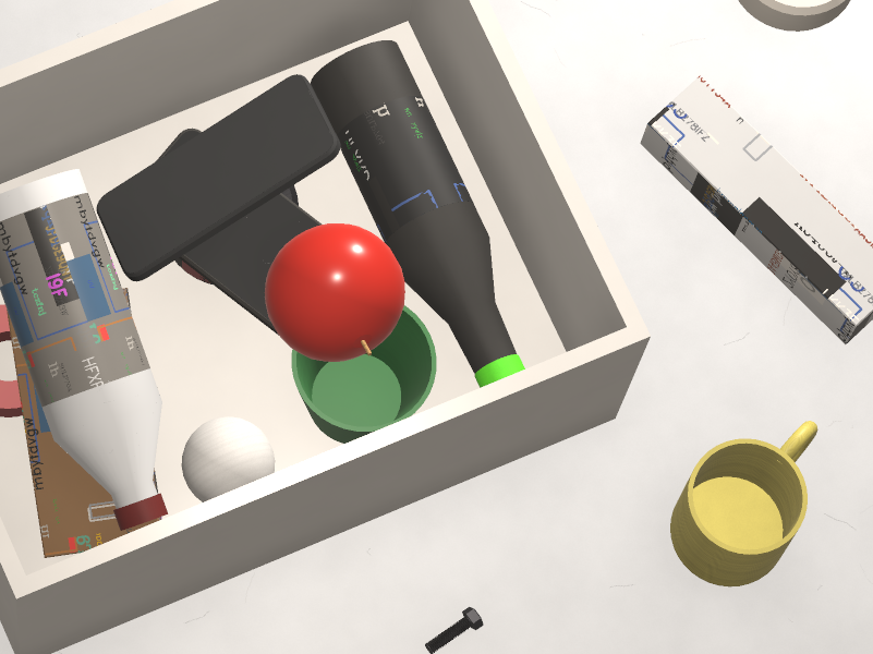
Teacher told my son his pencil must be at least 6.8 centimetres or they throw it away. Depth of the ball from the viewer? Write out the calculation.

Actual size ≈ 5.4 cm
Endpoints: (182, 471), (265, 437)
Size in the image = √((265 − 182)² + (471 − 437)²) = 90 px
Focal length ≈ 4270 px
Depth = focal length × actual size ÷ size in the image = 4270 × 5.4 ÷ 90 = 256.2 cm
